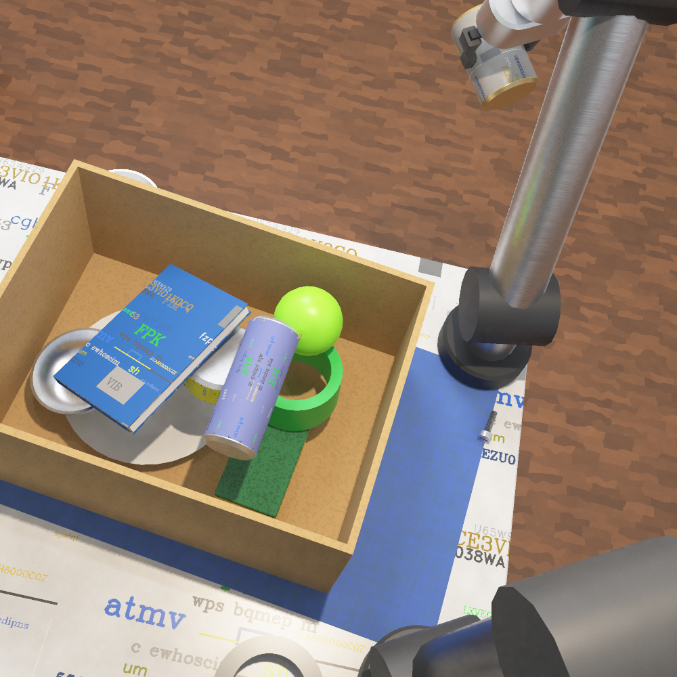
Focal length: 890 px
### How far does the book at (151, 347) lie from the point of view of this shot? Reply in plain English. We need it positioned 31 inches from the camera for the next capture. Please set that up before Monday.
Around 35 inches.

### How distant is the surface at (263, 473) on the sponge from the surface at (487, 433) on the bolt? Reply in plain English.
Somewhere around 11 inches.

